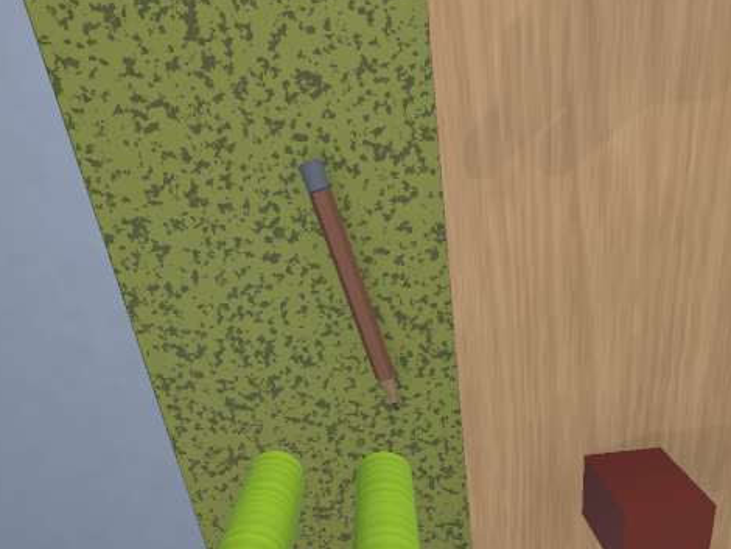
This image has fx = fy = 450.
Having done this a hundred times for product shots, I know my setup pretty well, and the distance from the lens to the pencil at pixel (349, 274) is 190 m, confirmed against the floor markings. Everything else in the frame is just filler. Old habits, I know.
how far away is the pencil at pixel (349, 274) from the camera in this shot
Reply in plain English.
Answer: I think there's been a mix-up: it looks like 190 millimeters, not 190 m.
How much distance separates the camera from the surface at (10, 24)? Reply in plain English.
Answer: Estimated at 830 millimeters.
